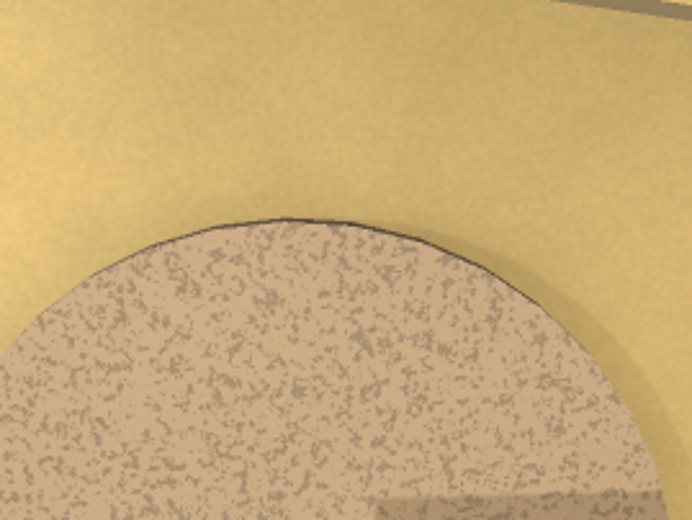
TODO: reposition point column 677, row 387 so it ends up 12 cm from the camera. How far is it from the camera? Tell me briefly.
About 15.7 cm from the camera.
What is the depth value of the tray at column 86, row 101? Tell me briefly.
Somewhere near 15.2 cm.
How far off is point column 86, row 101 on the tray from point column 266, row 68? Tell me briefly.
I get 2 cm.
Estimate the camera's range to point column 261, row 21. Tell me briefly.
Maybe 15.1 cm.
